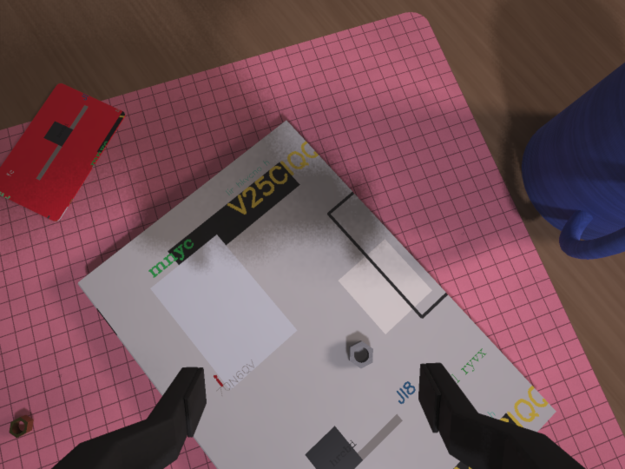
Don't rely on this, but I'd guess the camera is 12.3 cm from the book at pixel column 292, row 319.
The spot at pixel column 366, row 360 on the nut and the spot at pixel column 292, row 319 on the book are 4.8 cm apart.
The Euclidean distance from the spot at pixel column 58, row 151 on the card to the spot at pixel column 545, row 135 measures 31.8 cm.
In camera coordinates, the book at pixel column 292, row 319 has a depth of 22.1 cm.
